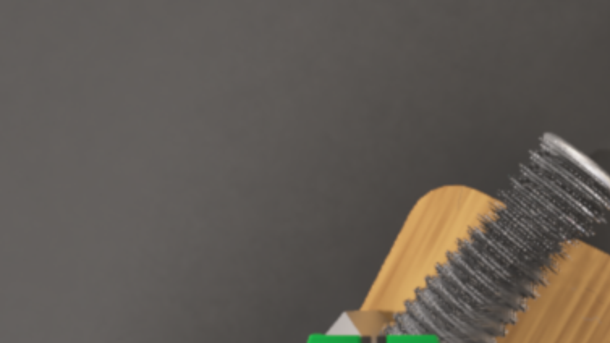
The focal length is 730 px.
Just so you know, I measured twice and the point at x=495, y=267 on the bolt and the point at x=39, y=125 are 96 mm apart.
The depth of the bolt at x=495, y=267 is 133 mm.
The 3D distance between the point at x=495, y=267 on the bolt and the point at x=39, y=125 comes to 96 mm.
